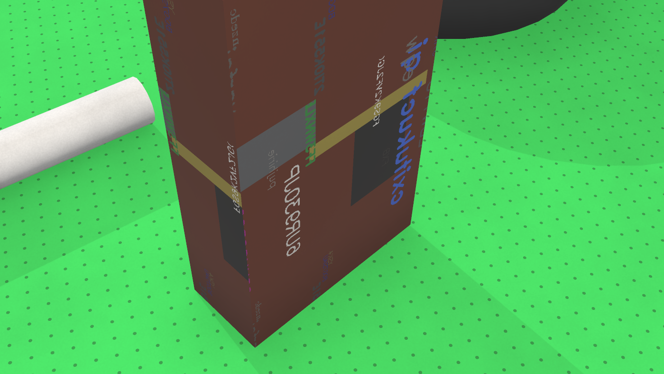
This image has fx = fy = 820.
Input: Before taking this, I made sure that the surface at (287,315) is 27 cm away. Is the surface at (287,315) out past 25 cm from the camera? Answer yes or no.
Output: yes
